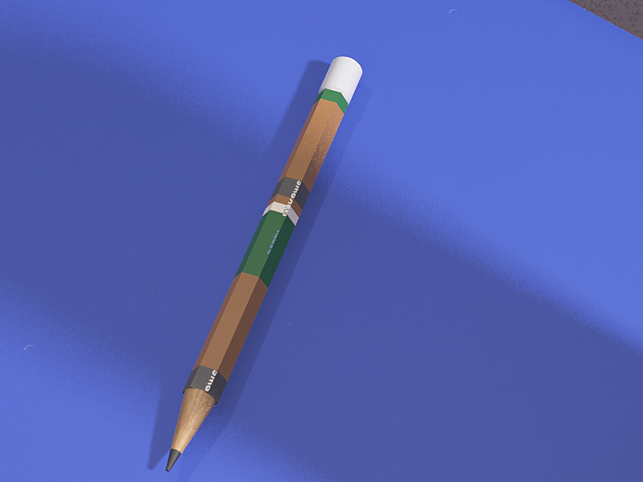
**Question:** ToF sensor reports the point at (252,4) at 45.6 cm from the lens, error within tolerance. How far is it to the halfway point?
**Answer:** 22.8 cm

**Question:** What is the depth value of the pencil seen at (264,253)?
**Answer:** around 39 cm

